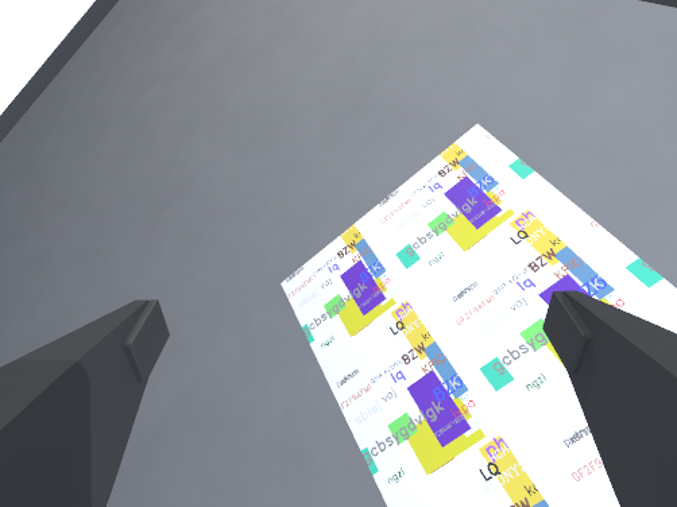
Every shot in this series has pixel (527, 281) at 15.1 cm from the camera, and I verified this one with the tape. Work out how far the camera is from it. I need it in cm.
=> 15.1
